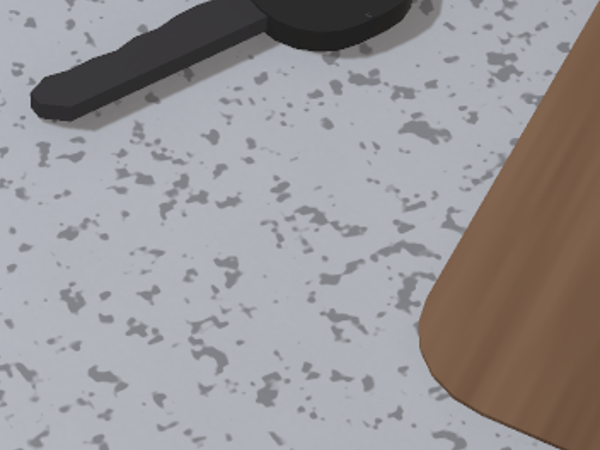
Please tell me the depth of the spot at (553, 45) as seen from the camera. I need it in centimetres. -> Depth: 31.4 centimeters.
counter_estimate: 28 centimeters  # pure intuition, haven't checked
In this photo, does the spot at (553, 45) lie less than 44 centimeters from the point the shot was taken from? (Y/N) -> Y
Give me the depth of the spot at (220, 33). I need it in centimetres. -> About 30.6 centimeters from the camera.
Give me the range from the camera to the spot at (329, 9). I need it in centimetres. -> Estimated at 31 centimeters.
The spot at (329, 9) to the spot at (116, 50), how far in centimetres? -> Somewhere around 2.9 centimeters.
